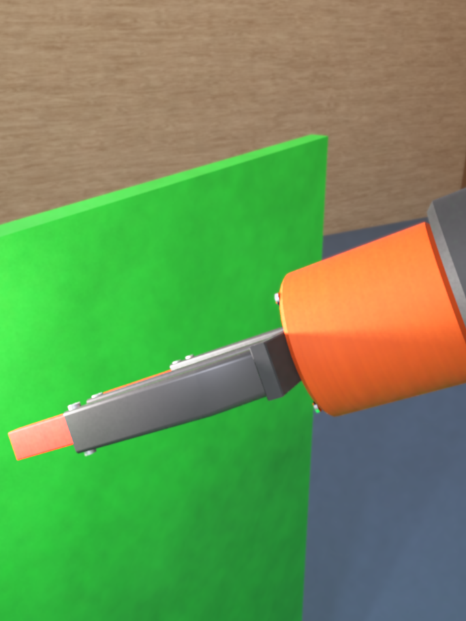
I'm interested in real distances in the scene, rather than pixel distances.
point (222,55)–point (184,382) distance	125.5 inches
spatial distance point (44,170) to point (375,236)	83 inches
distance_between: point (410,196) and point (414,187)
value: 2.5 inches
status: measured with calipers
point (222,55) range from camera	119.3 inches
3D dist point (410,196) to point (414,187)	2.5 inches
